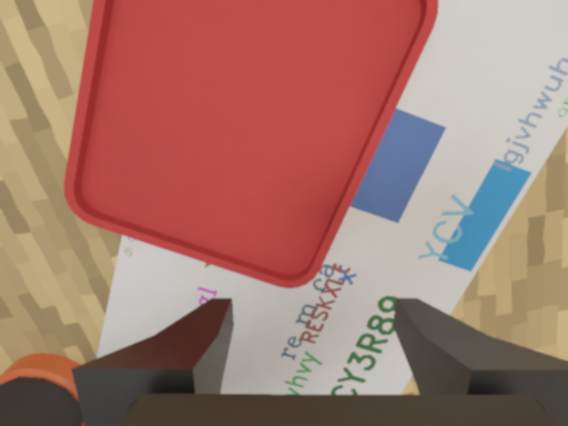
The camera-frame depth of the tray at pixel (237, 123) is 23.5 cm.
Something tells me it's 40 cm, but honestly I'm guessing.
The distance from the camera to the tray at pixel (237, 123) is 23.5 cm.
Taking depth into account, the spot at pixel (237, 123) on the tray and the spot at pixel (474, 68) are 16.2 cm apart.
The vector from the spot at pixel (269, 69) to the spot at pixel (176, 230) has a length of 13.6 cm.
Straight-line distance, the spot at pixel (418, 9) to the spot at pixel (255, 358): 29.7 cm.
